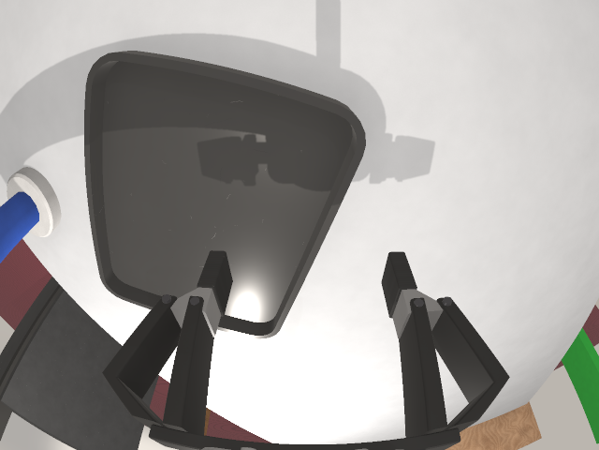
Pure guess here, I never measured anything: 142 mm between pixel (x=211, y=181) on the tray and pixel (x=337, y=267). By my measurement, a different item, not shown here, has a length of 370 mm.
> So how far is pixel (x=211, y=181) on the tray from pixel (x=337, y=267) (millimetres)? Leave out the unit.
152
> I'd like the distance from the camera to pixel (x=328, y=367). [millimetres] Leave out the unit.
419
